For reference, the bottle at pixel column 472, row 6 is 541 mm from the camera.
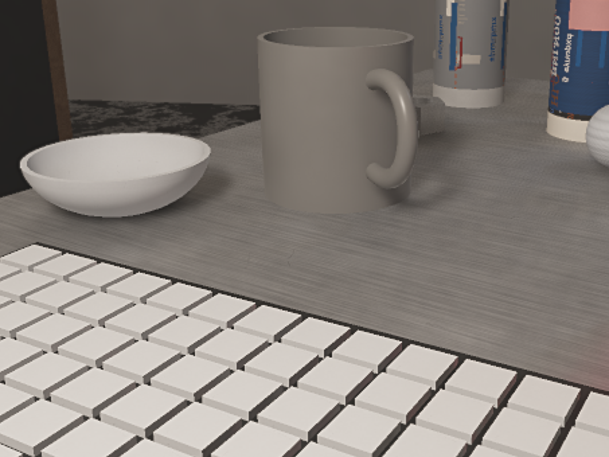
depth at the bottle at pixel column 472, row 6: 541 mm
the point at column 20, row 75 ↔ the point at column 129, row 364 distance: 1097 mm
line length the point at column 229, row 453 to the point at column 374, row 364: 49 mm
